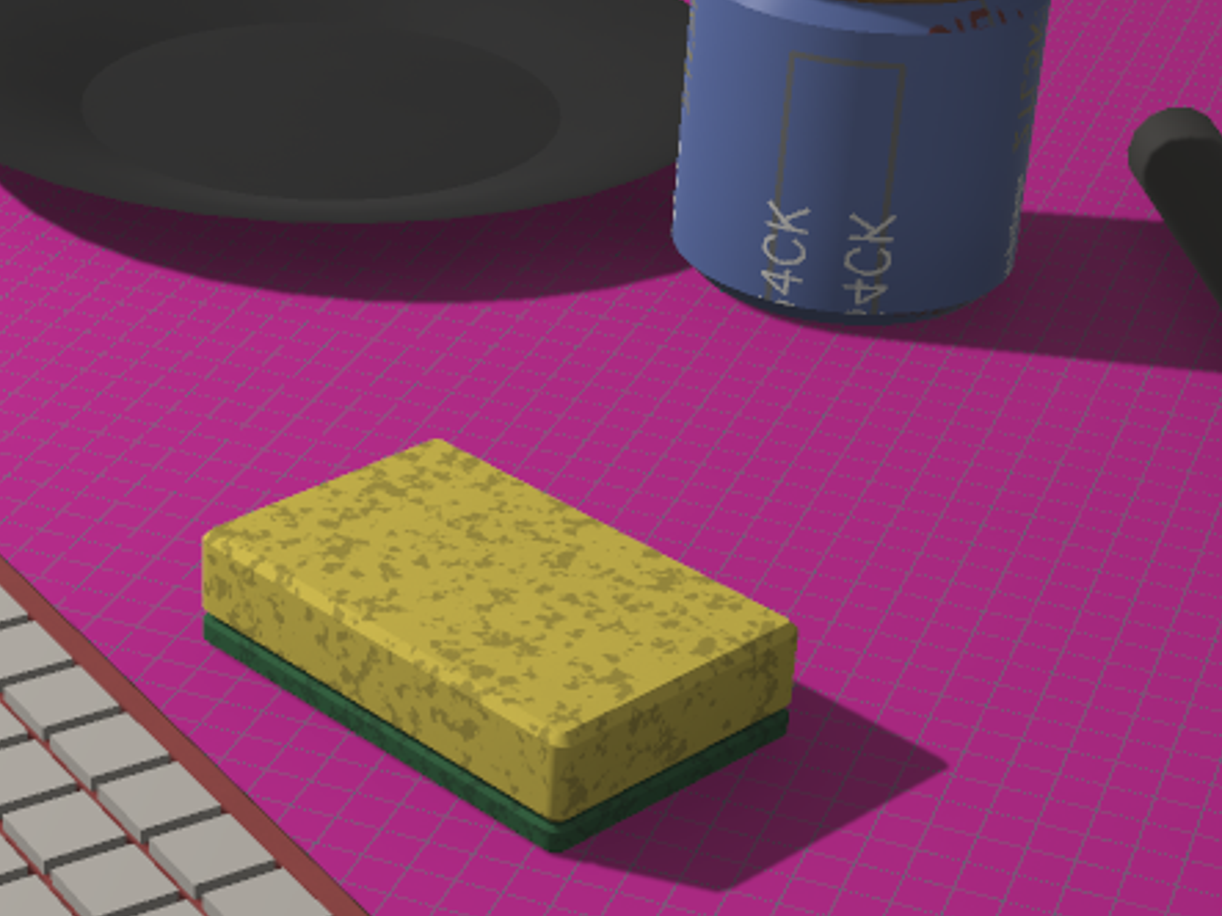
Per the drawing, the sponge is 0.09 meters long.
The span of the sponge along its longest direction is 0.09 meters.
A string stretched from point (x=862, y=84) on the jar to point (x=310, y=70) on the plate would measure 0.18 meters.
